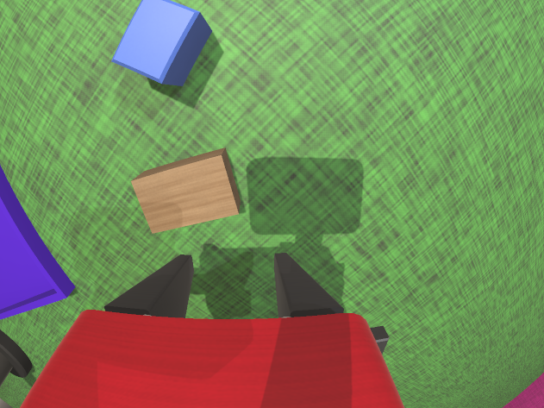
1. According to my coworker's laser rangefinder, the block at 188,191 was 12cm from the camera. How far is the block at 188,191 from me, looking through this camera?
12cm
